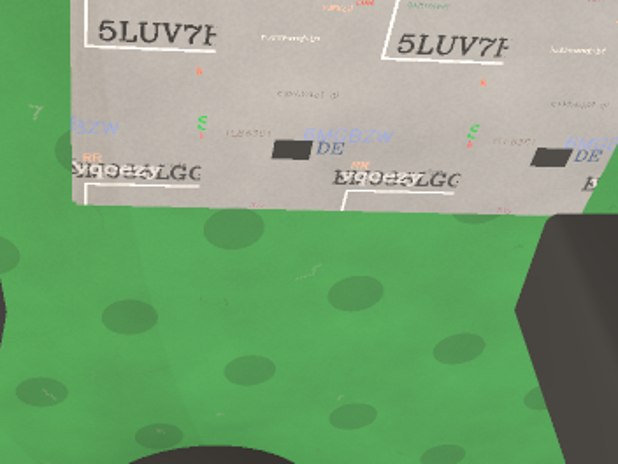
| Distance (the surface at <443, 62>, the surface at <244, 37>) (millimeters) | 40 |
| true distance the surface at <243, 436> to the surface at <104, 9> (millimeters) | 214 |
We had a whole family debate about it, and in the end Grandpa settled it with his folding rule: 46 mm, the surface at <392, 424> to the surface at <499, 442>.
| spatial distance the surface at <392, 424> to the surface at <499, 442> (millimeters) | 46 |
